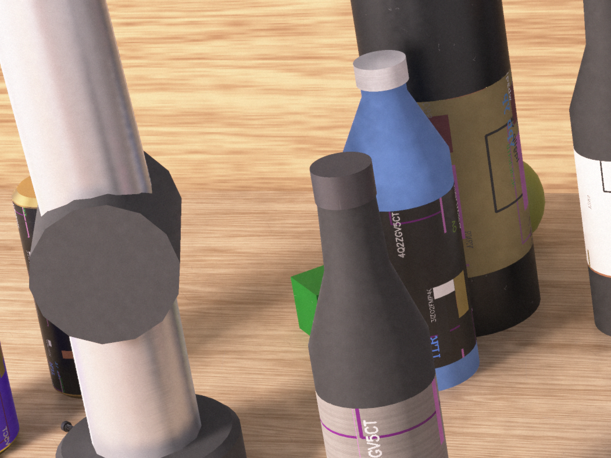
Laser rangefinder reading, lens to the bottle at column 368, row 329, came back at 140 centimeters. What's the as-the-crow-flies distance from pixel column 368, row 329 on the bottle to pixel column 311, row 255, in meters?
Roughly 0.53 m
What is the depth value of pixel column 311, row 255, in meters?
Roughly 1.93 m
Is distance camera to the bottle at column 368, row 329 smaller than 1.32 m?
No
